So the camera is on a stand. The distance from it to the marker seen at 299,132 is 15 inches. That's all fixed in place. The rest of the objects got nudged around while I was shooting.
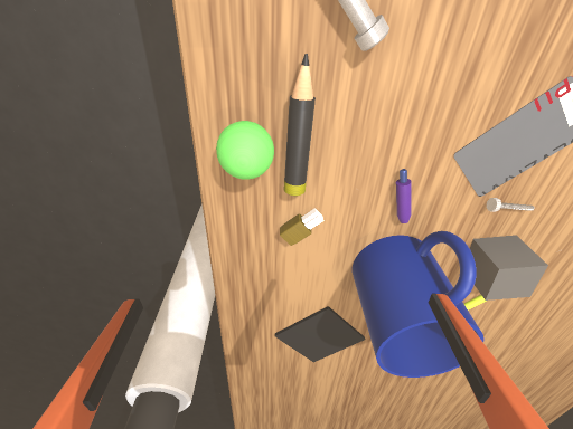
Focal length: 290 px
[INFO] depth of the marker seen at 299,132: 15 inches
